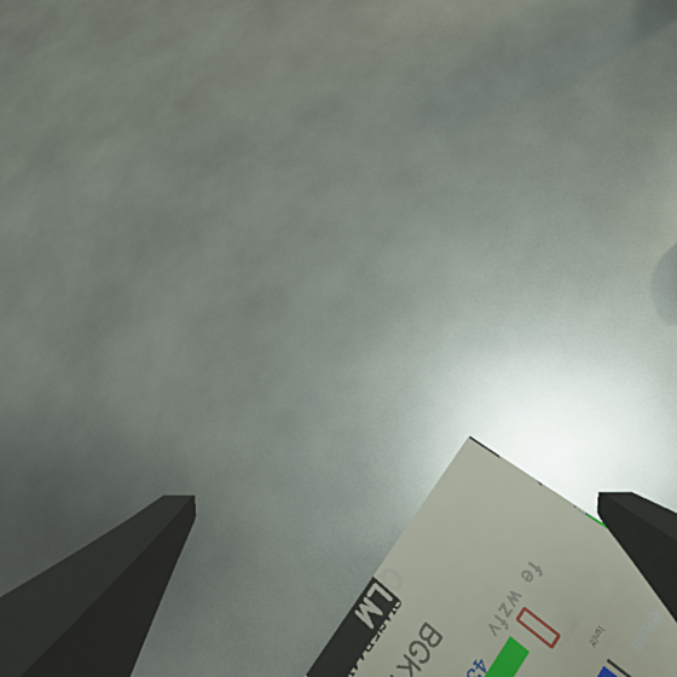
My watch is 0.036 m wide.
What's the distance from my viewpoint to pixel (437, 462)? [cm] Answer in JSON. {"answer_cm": 21}
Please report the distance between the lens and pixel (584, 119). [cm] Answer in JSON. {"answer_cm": 24.4}
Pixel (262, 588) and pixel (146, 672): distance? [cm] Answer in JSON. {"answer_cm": 5.8}
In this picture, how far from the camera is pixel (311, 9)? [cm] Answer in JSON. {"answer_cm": 32.9}
